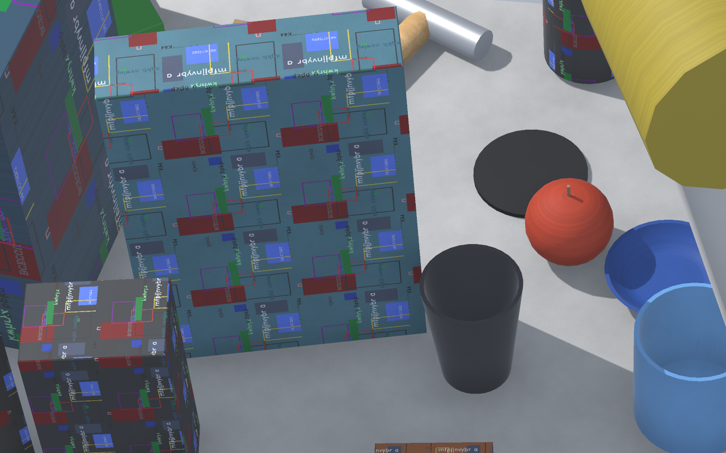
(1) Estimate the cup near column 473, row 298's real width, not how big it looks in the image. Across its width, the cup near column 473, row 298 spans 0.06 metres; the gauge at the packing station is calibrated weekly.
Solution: 0.06 metres.
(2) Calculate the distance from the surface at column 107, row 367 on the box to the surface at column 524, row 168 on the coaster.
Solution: Roughly 0.39 metres.
